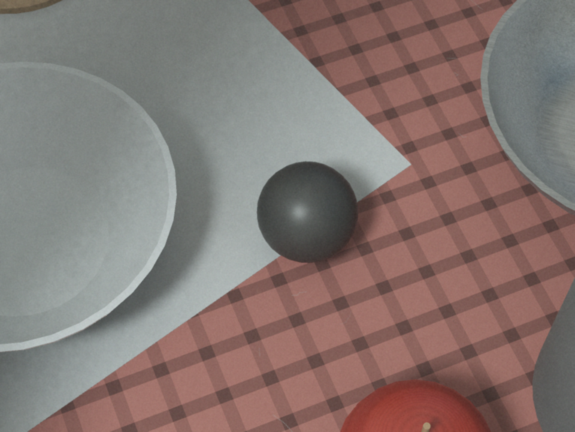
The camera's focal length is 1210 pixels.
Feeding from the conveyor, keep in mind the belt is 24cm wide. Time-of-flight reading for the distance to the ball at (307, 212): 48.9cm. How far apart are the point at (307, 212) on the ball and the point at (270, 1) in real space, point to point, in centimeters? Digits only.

14.9

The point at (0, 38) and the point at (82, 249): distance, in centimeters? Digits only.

12.8

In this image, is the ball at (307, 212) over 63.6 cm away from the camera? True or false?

false

